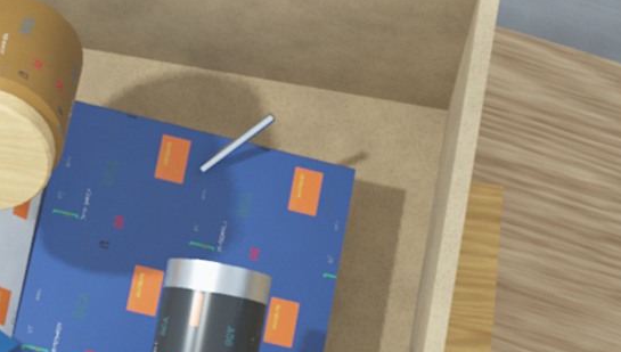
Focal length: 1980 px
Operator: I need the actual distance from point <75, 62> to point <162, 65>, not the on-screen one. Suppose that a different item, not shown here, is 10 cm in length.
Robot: 21 cm
